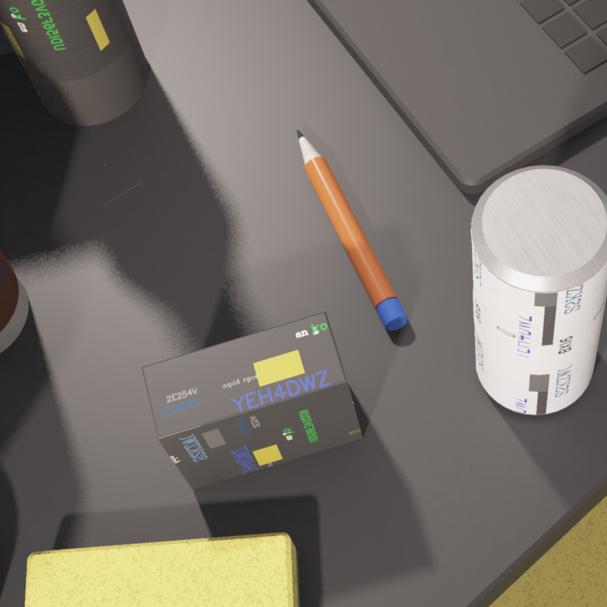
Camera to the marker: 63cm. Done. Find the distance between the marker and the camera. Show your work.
Depth = 63.0 cm (given)
No estimate is needed, so the answer is 63.0 cm.
